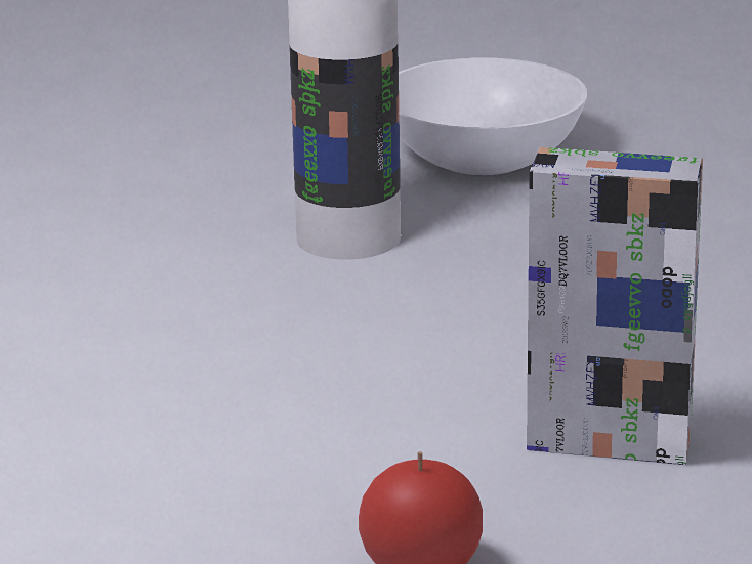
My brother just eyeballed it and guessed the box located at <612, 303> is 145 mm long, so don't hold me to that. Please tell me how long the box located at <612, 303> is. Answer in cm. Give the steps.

Depth ≈ 113.8 cm
Edge pixels: (603, 456), (617, 153)
Span in the image = √((617 - 603)² + (456 - 153)²) = 303 px
Focal length ≈ 2000 px
True span = depth · span in the image / focal length = 113.8 · 303 / 2000 = 17.2 cm
